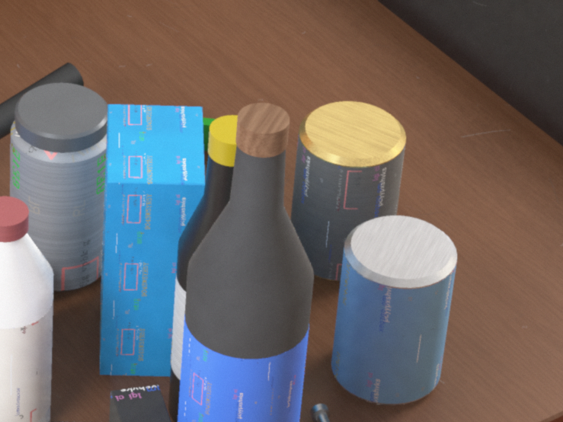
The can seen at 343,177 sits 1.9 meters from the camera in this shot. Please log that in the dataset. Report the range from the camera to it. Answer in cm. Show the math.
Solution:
Depth ≈ 190.0 cm (as stated)
So the depth is 190.0 cm.
